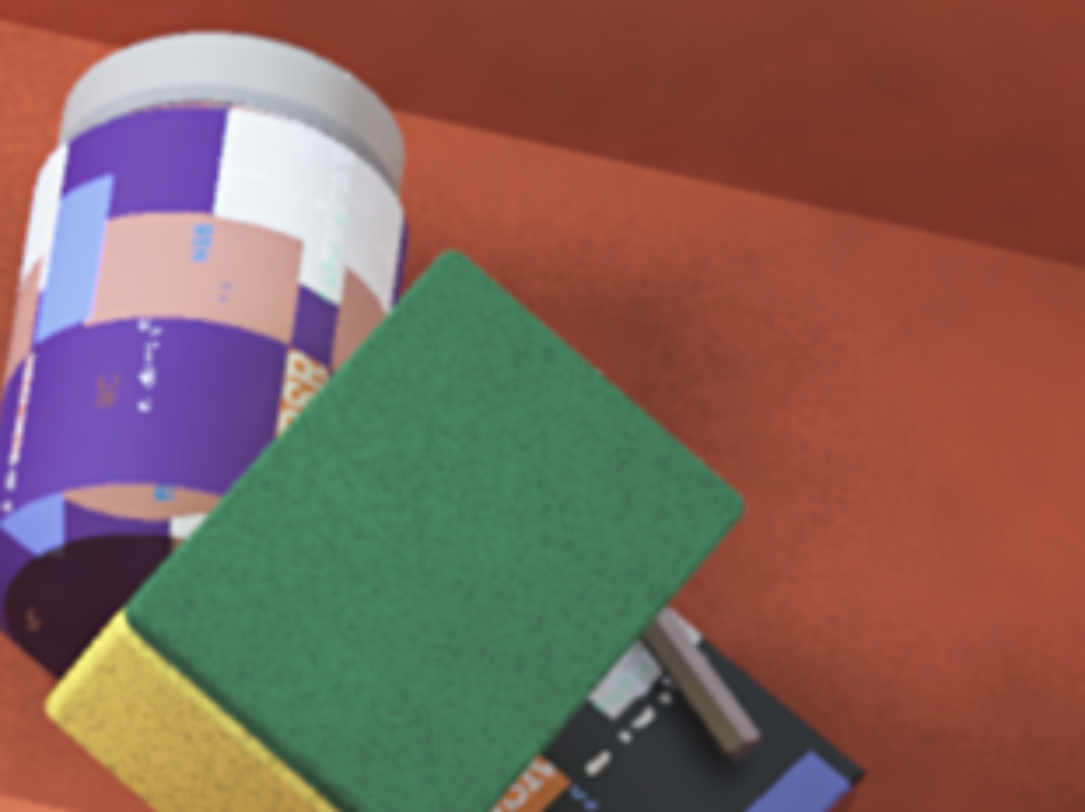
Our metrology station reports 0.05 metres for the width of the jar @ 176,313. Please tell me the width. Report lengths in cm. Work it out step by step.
Actual size ≈ 5.0 cm, as given
Answer: 5.0 cm
